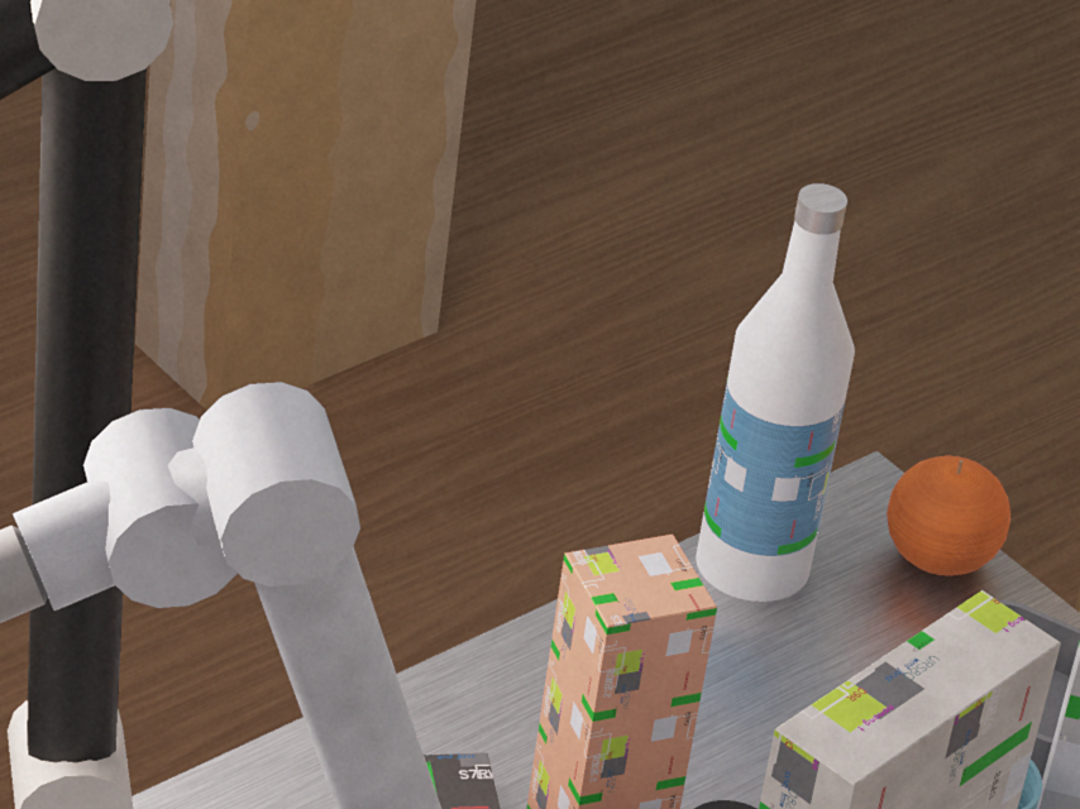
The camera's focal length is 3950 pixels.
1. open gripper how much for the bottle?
0.08 m.
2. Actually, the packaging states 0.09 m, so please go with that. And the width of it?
0.09 m.
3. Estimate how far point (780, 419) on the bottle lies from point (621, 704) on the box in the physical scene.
0.35 m.
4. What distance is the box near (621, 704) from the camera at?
2.74 m.
